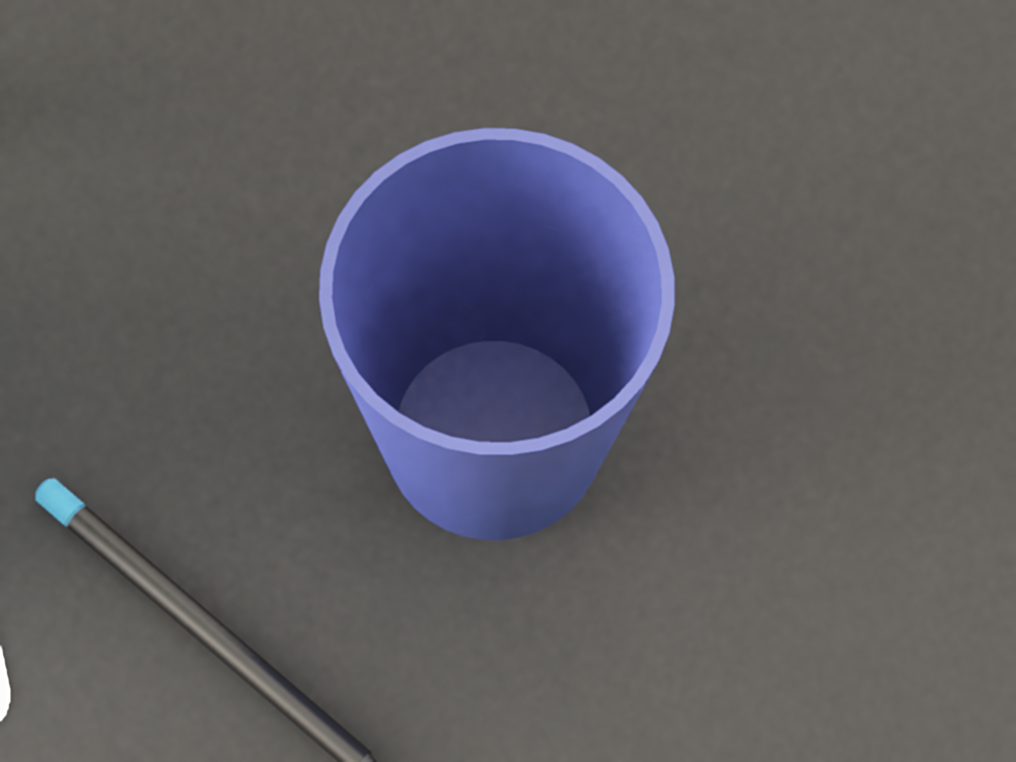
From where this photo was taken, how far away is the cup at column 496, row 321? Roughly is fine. 30 inches
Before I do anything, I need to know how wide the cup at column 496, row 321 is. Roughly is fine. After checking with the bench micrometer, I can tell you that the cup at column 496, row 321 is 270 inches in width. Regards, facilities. It looks closer to 3 inches, so I'd double-check that 270 inches.
